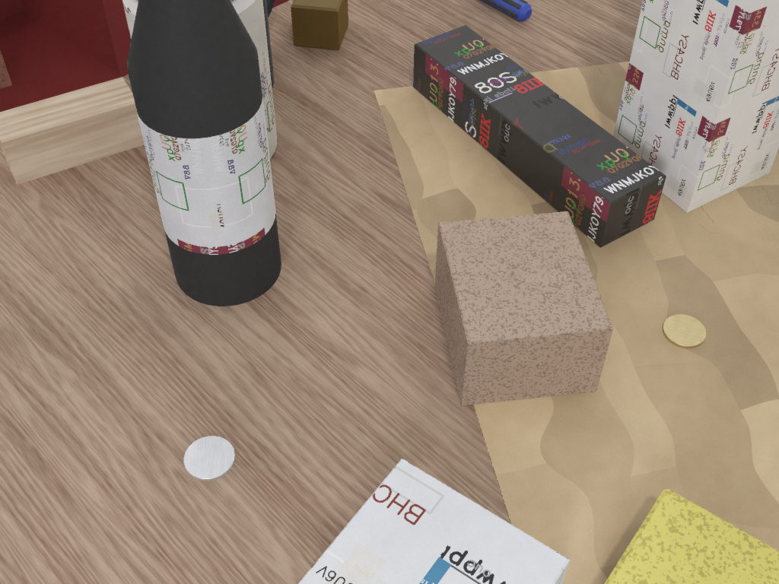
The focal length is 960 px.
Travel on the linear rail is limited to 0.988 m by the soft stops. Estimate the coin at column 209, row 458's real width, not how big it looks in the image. 0.024 m
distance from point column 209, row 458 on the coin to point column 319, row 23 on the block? 0.352 m
